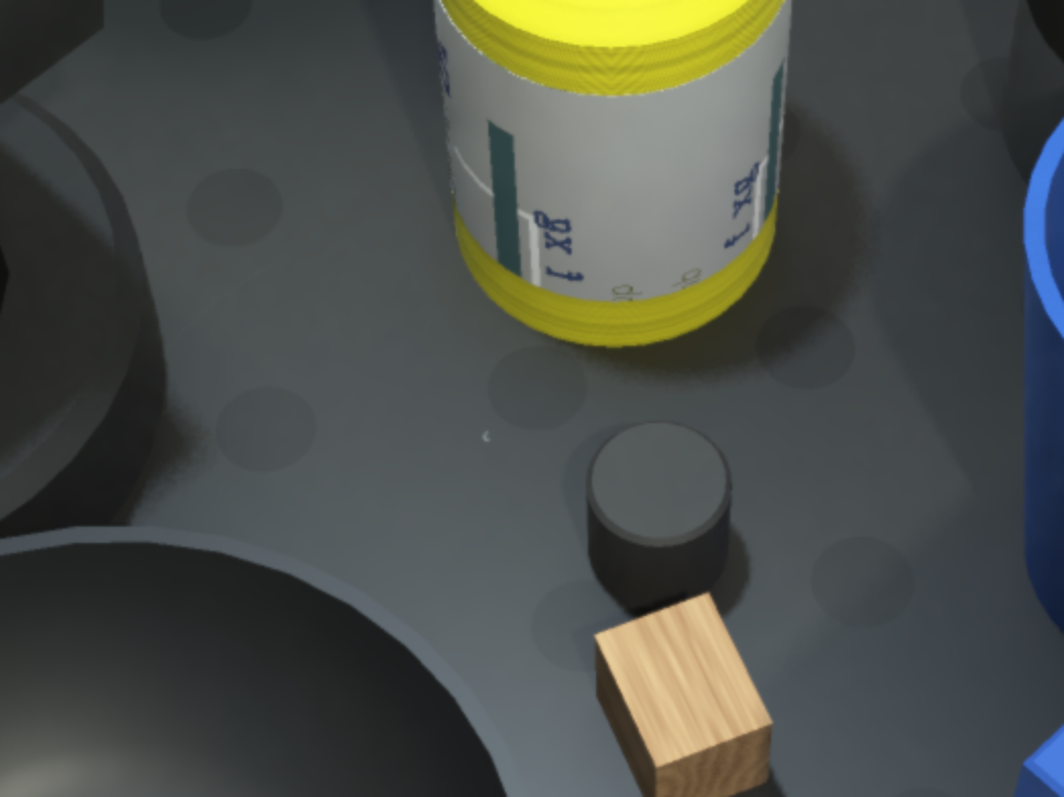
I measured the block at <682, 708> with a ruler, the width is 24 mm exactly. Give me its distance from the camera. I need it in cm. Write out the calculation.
True size = 2.4 cm (your figure)
Opposite edges: (617, 737), (747, 677)
Size in pixels = sqrt((747 - 617)^2 + (737 - 677)^2) = 143 px
Focal length ≈ 2960 px
Distance from the camera = focal length * true size / size in pixels = 2960 * 2.4 / 143 = 49.7 cm
